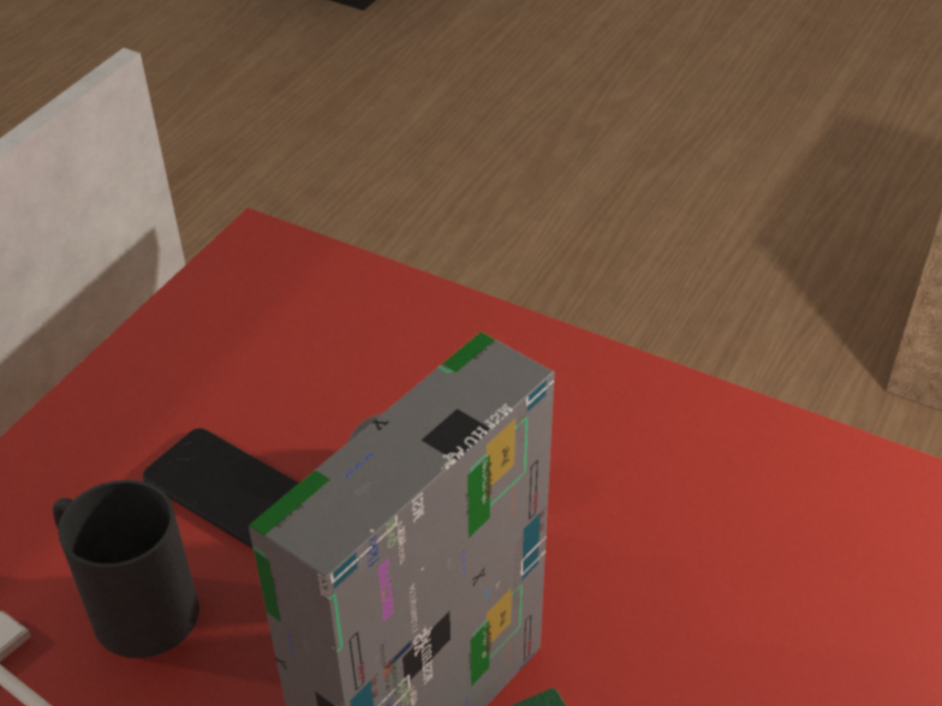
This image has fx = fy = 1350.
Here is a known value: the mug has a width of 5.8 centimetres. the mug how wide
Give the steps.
Physical span ≈ 5.8 cm (given)
No estimate is needed, so the answer is 5.8 cm.
